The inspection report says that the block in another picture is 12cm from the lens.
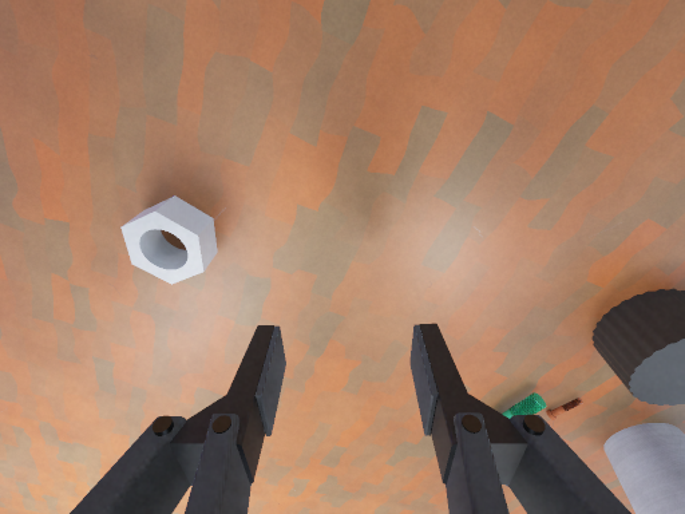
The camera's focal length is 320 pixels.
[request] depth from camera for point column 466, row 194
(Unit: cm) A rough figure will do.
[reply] Depth: 14cm.
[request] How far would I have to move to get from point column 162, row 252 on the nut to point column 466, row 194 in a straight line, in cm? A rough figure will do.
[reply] About 14cm apart.
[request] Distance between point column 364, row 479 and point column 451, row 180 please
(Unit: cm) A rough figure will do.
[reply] Looks like 27cm.
